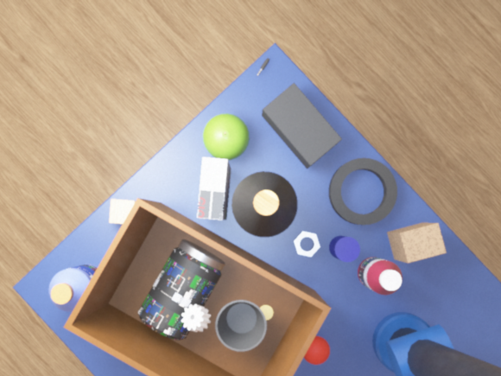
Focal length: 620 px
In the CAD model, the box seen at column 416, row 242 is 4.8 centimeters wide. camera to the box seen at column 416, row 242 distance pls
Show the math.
Real span = 4.8 cm (your figure)
Edge pixels: (412, 226), (421, 259)
Span in pixels = √((421 − 412)² + (259 − 226)²) = 34 px
Depth = focal length × real span ÷ span in pixels = 620 × 4.8 ÷ 34 = 87.5 cm
